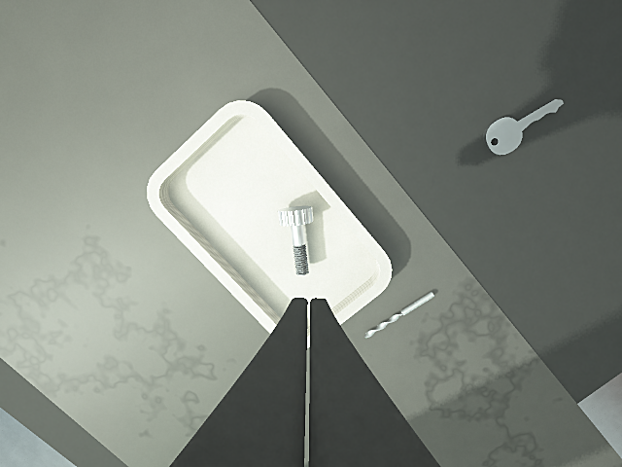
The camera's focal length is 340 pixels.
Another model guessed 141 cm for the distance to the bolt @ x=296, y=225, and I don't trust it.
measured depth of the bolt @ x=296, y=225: 17.9 cm
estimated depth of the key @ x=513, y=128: 18.6 cm
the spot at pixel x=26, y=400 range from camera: 22.7 cm
